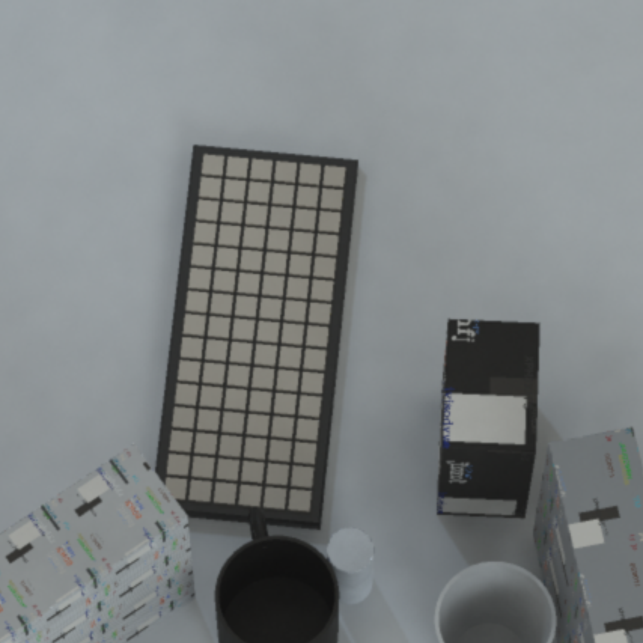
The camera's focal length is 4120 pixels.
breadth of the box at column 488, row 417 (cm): 7
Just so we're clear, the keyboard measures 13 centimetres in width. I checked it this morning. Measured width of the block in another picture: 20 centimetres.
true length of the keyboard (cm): 30
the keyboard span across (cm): 13
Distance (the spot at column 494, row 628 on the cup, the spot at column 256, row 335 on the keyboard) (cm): 30
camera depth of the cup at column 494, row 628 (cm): 314
